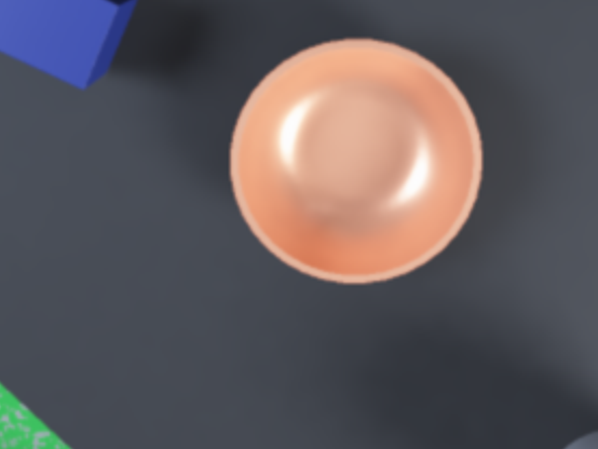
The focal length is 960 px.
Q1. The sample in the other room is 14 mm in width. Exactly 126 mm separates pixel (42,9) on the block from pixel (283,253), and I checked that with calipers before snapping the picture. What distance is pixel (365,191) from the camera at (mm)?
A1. Roughly 396 mm.

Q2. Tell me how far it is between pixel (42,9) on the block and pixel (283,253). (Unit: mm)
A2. 126 mm.

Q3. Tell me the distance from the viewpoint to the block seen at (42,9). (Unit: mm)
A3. Roughly 343 mm.

